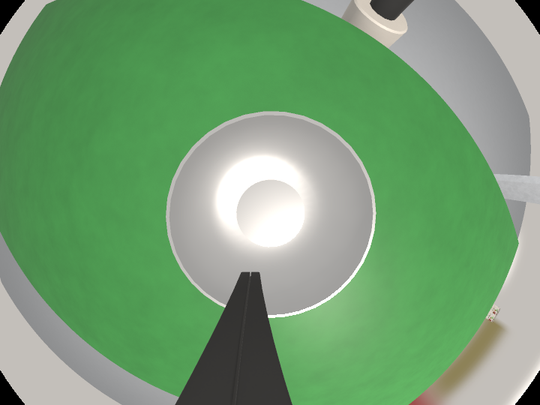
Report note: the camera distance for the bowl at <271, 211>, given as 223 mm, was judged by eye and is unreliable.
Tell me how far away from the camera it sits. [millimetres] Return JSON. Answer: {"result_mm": 187}
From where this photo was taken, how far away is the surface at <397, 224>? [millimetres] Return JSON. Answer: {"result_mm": 202}
